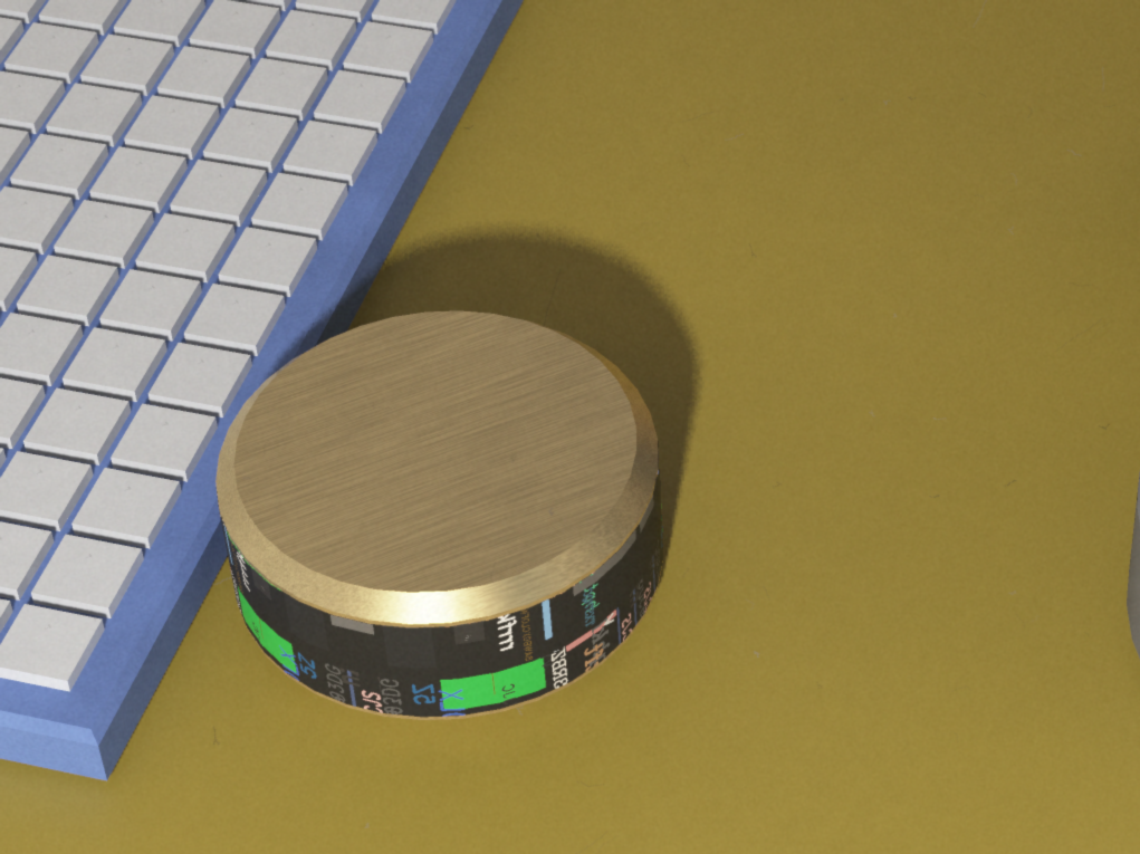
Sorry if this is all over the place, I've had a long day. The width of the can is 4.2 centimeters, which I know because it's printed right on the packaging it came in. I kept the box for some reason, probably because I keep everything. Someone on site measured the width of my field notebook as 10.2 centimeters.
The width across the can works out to 4.2 centimeters.
